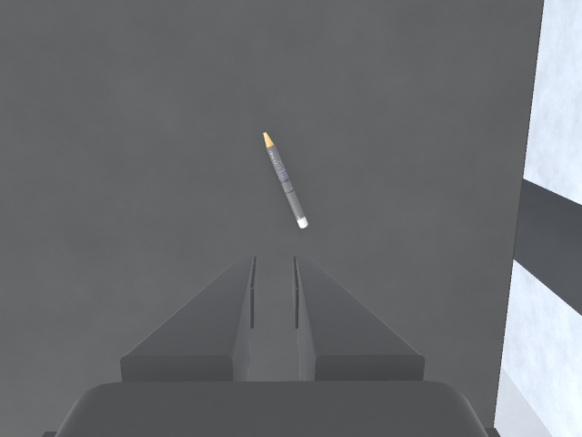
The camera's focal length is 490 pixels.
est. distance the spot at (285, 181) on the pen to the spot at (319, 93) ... 7.3 cm.
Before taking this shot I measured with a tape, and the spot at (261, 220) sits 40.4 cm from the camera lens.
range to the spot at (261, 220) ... 40.4 cm.
